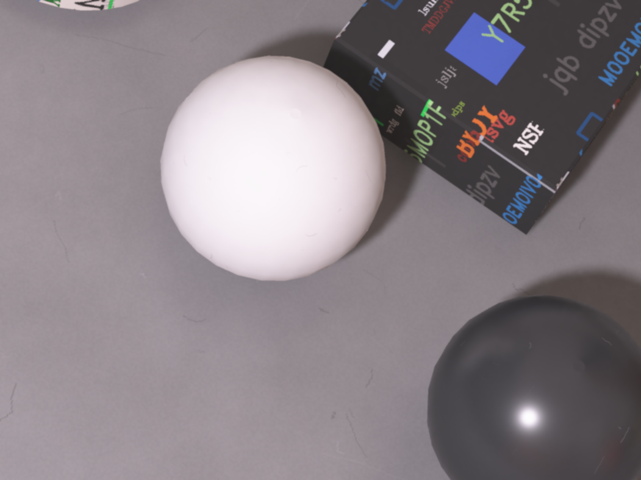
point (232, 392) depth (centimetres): 51.7
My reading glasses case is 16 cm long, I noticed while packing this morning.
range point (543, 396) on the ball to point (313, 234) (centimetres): 6.9
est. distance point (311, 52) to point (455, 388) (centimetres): 12.5
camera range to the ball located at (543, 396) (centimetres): 47.3
